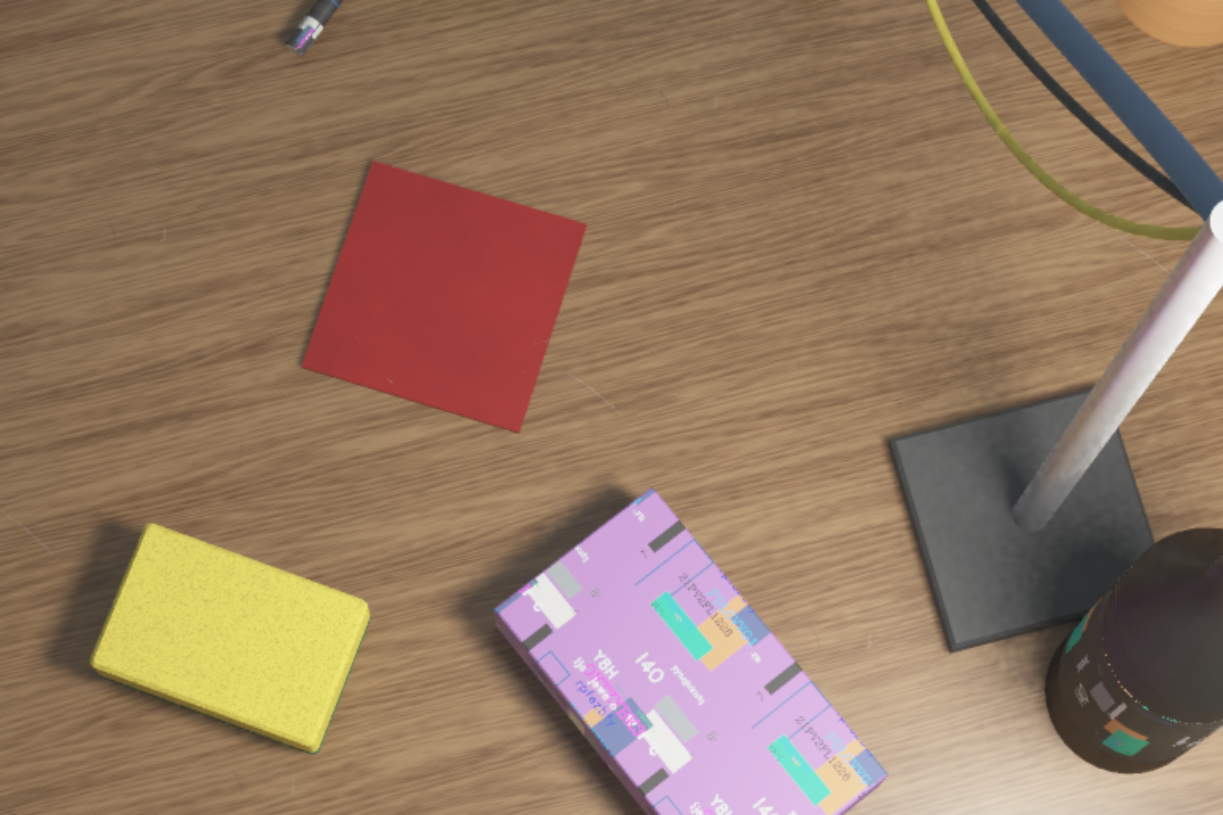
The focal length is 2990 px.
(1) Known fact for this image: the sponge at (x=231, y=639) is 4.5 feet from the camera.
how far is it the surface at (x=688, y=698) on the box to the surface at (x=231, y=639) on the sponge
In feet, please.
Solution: 0.7 feet
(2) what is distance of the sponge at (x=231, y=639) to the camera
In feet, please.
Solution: 4.5 feet
